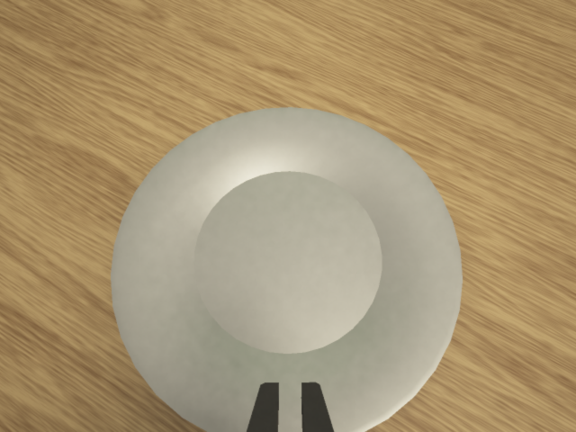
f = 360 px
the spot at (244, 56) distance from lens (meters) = 0.279
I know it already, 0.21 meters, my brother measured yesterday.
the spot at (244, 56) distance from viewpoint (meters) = 0.21
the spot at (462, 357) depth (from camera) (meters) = 0.148
